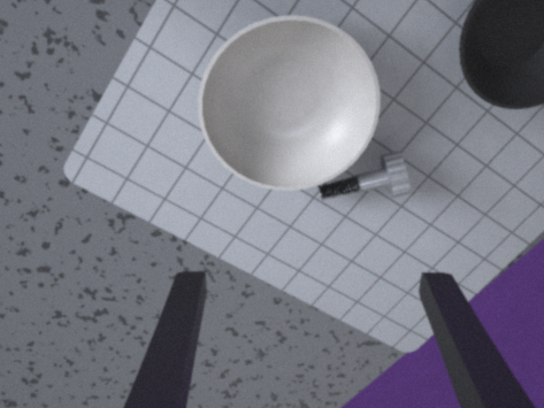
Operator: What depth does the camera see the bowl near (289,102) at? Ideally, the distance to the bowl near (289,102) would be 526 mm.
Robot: Around 406 mm.
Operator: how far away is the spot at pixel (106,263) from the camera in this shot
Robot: Around 484 mm.
